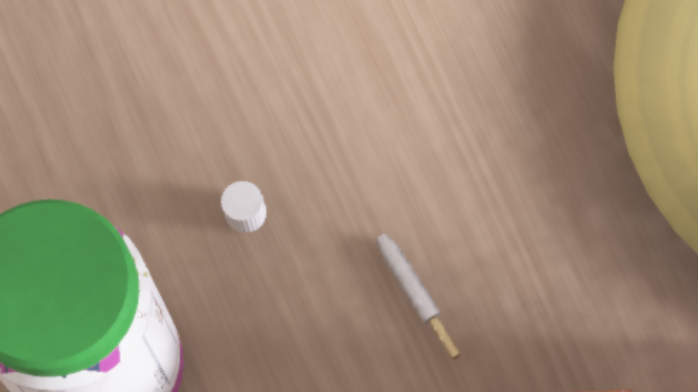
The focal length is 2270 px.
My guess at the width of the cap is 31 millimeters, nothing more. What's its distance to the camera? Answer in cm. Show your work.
Real size ≈ 1.5 cm
Edges: (224, 213), (262, 200)
Size in pixels = √((262 - 224)² + (213 - 200)²) = 40 px
Depth = focal length · real size / size in pixels = 2270 · 1.5 / 40 = 85.1 cm
